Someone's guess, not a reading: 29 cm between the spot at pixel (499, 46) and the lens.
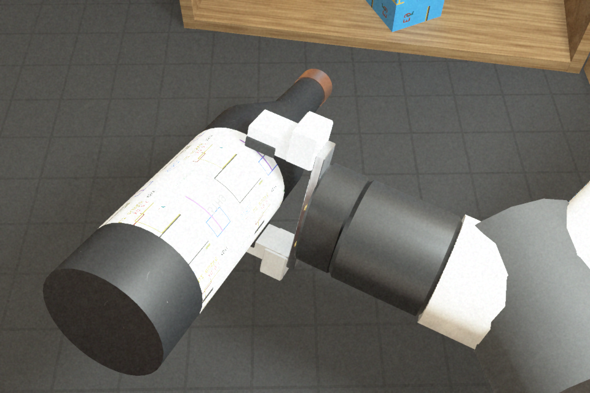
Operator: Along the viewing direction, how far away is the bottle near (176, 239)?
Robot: 35.3 cm from the camera.
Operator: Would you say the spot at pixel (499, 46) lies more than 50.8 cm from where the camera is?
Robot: yes
